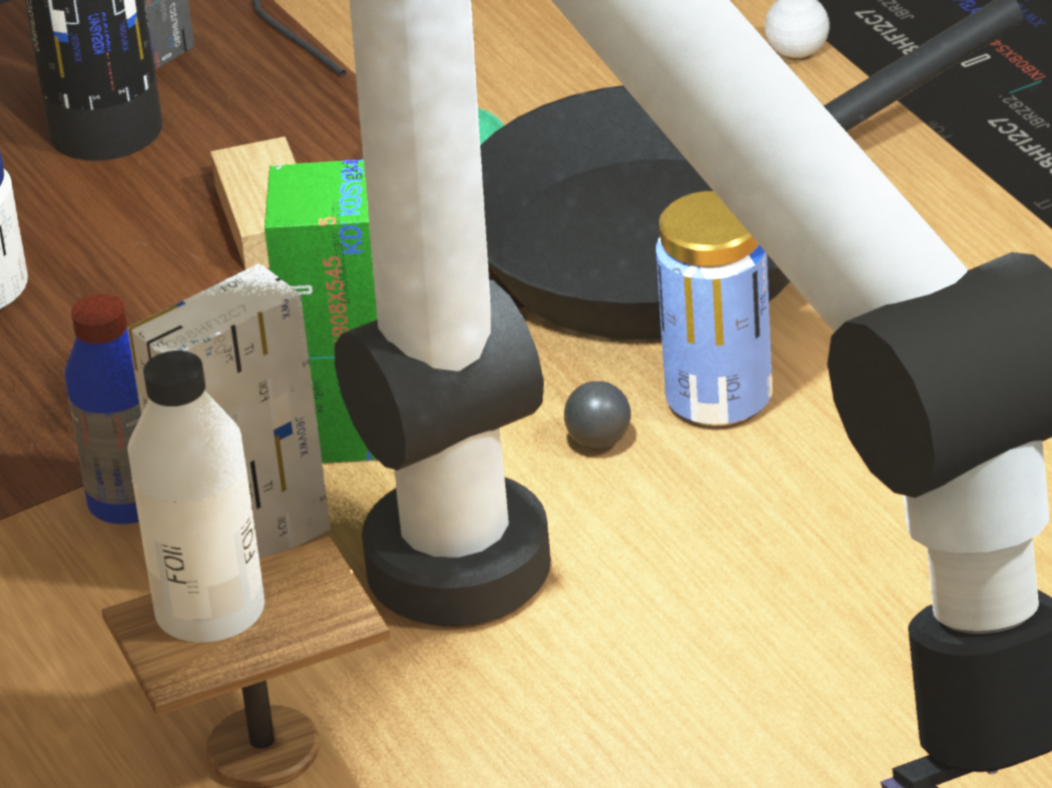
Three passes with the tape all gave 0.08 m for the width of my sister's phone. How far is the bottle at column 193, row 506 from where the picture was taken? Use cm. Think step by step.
Physical size ≈ 5.7 cm
Edges: (136, 504), (247, 487)
Apparent size = sqrt((247 - 136)^2 + (504 - 487)^2) = 112 px
Focal length ≈ 4030 px
Depth = focal length * physical size / apparent size = 4030 * 5.7 / 112 = 205.1 cm
